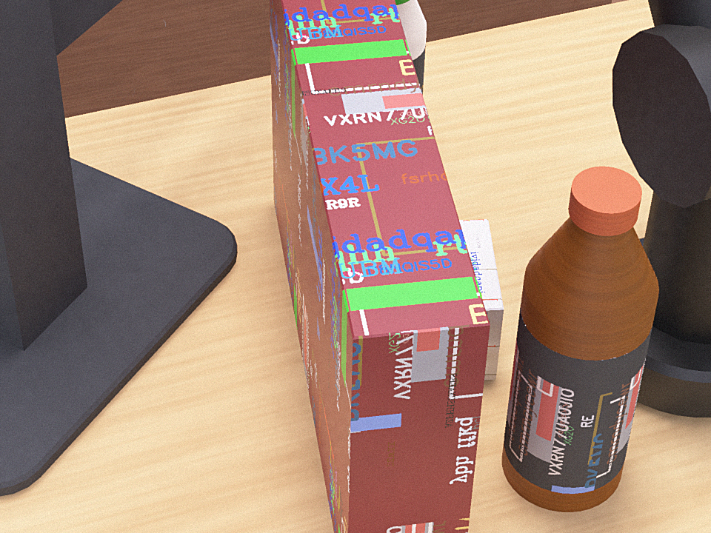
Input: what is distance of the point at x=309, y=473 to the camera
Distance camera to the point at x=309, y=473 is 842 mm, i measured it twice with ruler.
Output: No need to estimate: it's 842 mm.
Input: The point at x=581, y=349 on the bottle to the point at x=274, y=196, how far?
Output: I get 283 mm.
